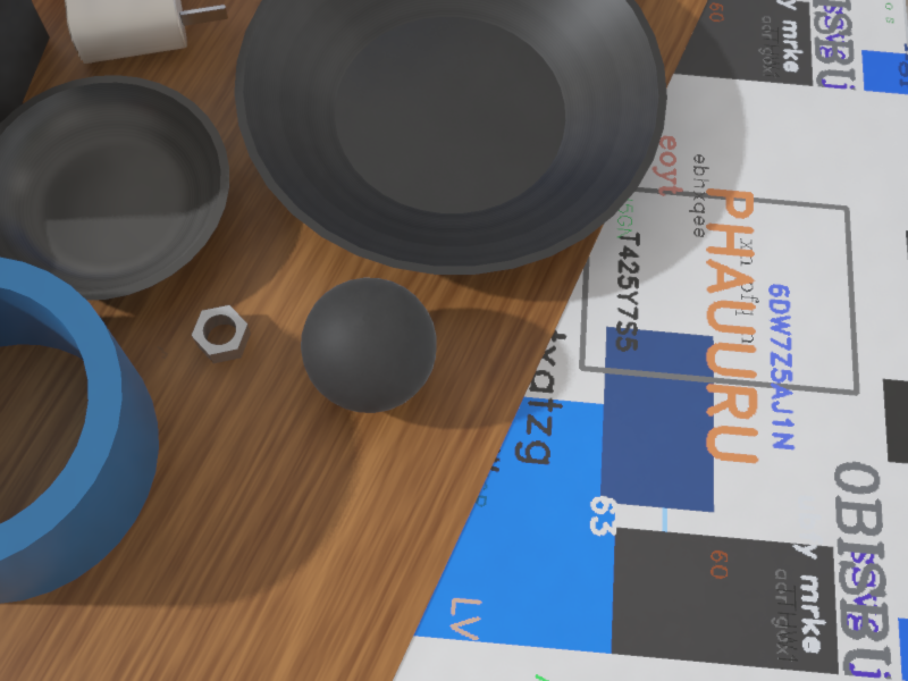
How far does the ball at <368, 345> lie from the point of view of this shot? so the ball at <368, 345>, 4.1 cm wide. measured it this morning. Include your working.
True span ~ 4.1 cm (your figure)
Edges: (301, 345), (435, 345)
Span in pixels = 435 - 301 = 134 px
Focal length ~ 1100 px
Depth = focal length * true span / span in pixels = 1100 * 4.1 / 134 = 33.7 cm
